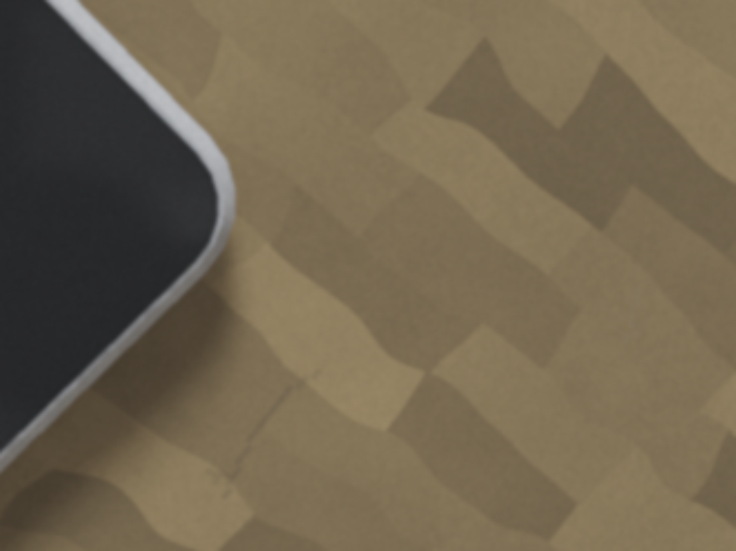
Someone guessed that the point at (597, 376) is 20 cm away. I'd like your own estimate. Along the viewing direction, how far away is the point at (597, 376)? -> Depth: 14.6 cm.
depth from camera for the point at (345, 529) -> 14.1 cm or so.
